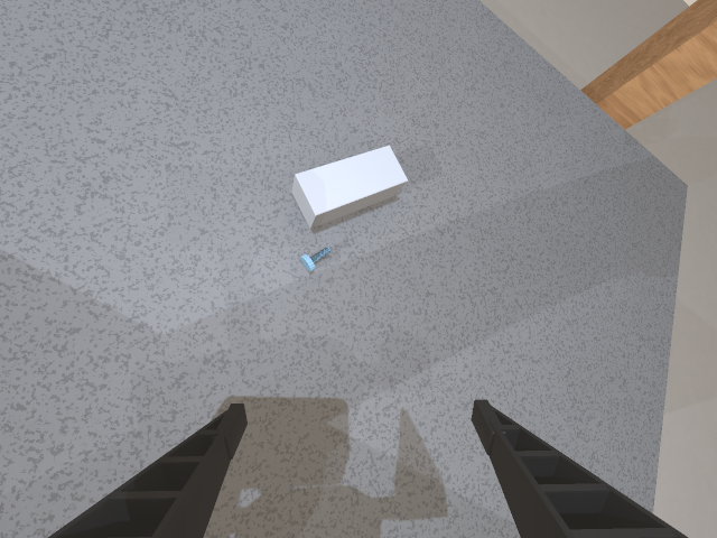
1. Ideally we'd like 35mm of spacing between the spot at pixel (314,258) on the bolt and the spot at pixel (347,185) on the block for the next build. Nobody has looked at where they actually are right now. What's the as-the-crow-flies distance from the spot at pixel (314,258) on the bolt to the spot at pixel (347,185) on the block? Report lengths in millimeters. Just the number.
64
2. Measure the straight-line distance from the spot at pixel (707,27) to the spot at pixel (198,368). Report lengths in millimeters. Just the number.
1569
